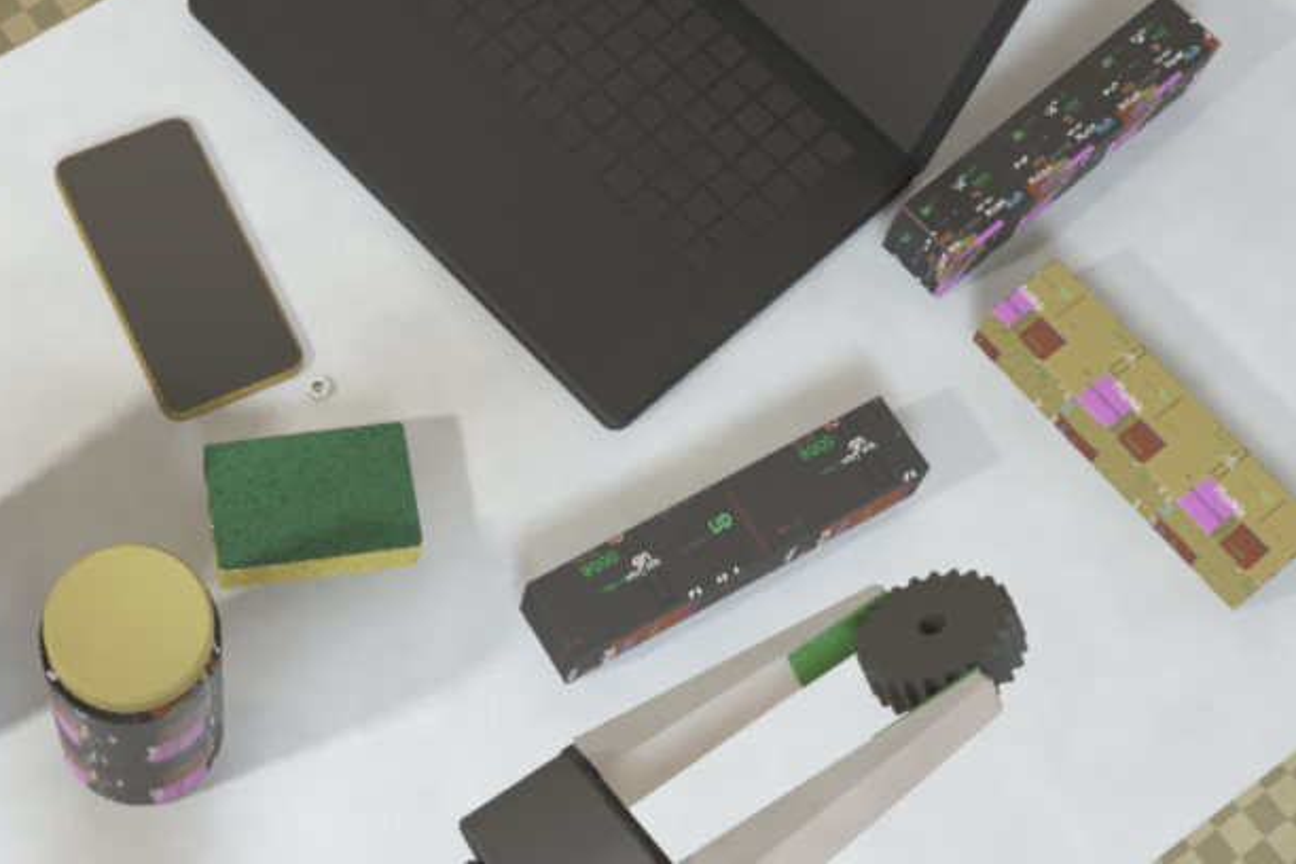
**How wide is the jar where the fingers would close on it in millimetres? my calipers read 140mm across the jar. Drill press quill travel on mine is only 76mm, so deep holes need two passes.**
140mm

